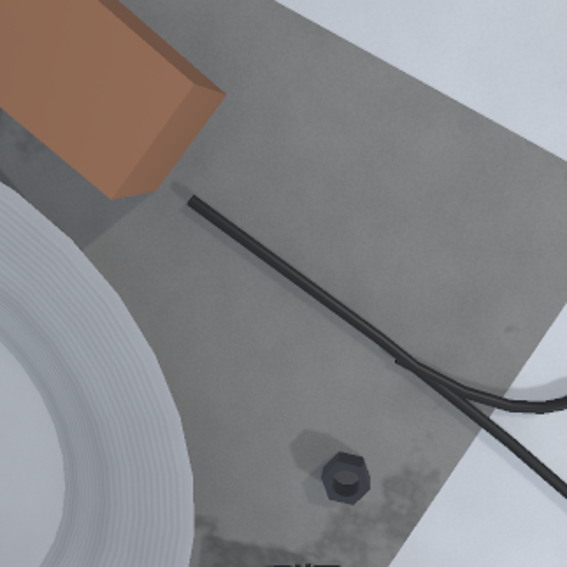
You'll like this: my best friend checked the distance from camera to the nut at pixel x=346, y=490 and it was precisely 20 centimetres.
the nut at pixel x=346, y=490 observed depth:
20 centimetres
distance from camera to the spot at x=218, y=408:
20 centimetres
